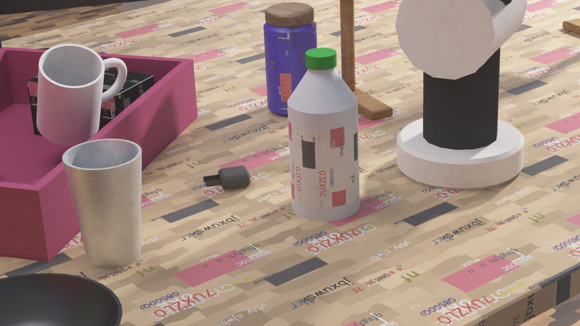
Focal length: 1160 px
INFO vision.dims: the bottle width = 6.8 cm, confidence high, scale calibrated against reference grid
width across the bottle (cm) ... 6.8
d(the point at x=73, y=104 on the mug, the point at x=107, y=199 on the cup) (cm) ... 21.2
